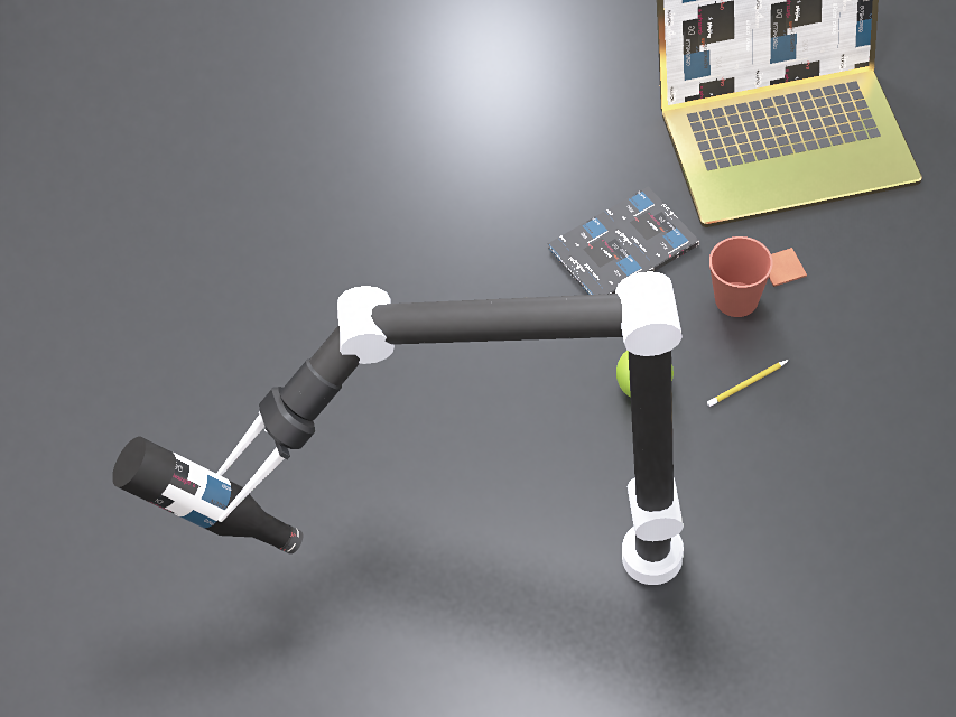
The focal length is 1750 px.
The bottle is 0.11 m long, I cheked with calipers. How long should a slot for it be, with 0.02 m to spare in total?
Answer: 0.13 m.
